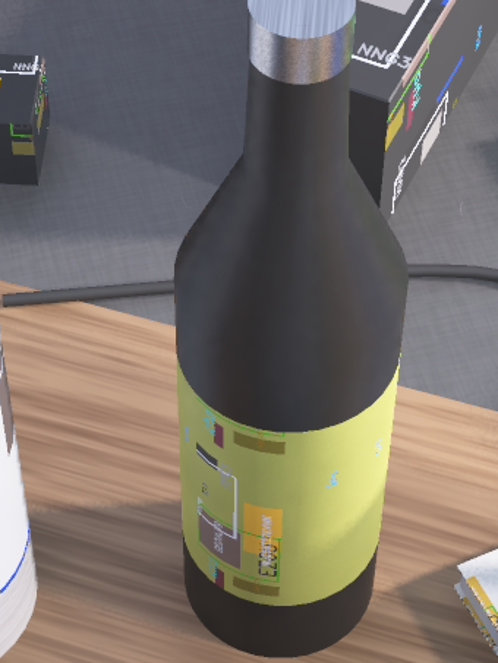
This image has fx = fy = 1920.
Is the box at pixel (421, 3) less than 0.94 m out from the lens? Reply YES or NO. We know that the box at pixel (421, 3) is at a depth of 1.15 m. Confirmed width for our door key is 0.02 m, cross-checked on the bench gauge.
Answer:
NO
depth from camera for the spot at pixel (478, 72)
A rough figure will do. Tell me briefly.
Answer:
The camera is 1.29 m from the spot at pixel (478, 72).
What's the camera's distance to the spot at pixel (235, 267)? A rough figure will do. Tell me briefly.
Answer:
0.8 m.
